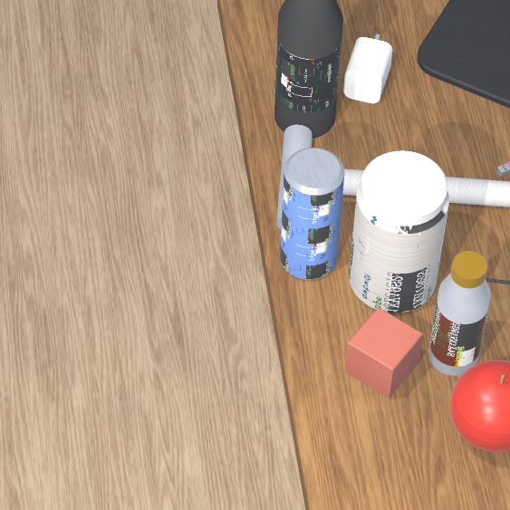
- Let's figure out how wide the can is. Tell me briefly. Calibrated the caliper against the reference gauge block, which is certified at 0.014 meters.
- Approximately 0.05 meters.
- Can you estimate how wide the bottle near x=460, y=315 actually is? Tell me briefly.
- I'd put it at 0.04 meters.
